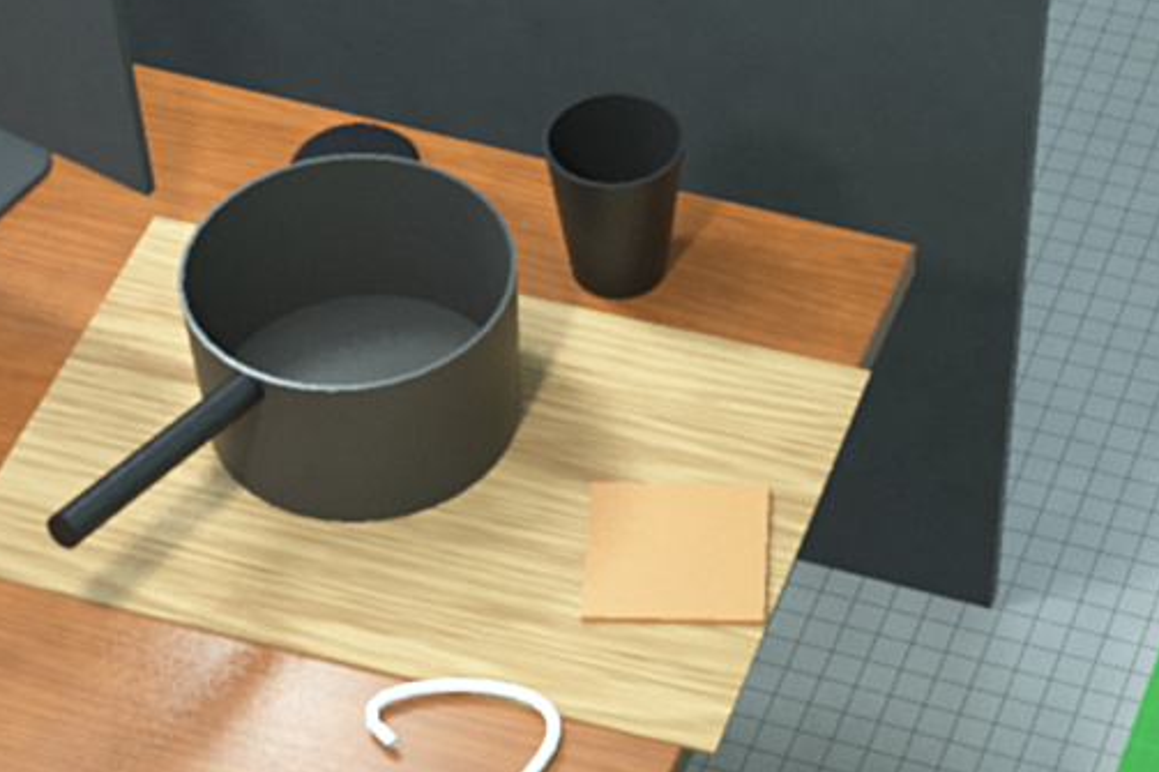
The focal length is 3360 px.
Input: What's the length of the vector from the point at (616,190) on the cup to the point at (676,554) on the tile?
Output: The distance is about 0.8 ft.
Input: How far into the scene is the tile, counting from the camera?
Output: Somewhere near 6.5 ft.
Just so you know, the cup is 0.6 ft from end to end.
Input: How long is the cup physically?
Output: From what you told me, 0.6 ft.
